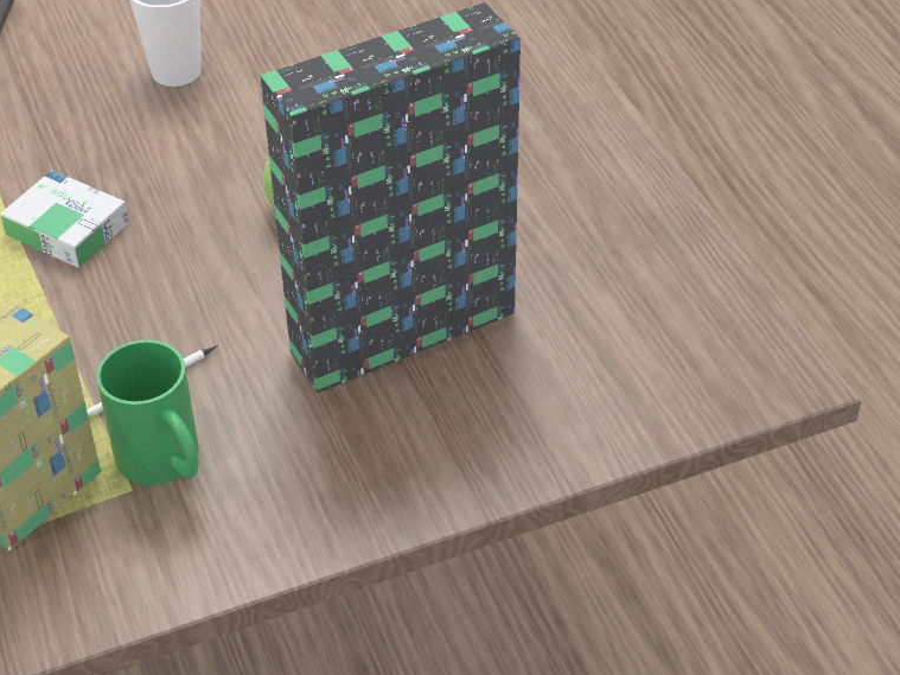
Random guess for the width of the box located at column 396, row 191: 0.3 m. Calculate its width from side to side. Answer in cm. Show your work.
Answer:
Depth ≈ 139.9 cm
Edge pixels: (276, 211), (516, 185)
Span in pixels = √((516 - 276)² + (211 - 185)²) = 241 px
Focal length ≈ 1730 px
True span = depth · span in pixels / focal length = 139.9 · 241 / 1730 = 19.5 cm
